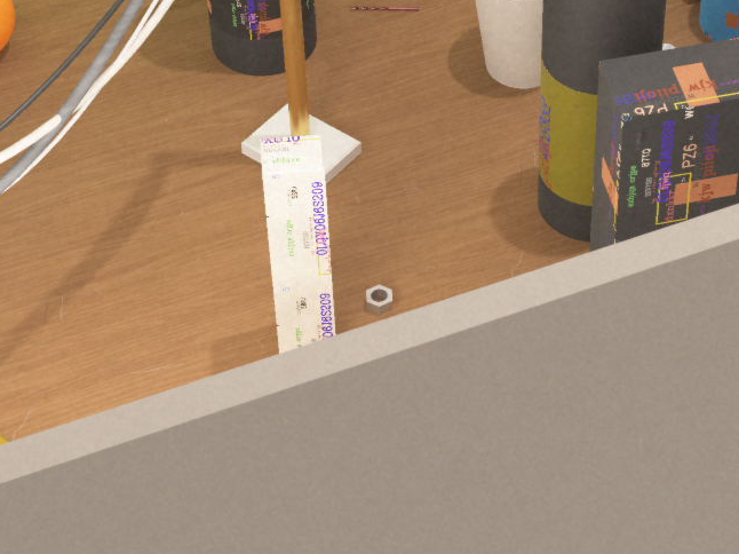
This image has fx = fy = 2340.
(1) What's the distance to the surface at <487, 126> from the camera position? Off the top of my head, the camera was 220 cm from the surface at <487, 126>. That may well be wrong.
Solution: 187.9 cm.
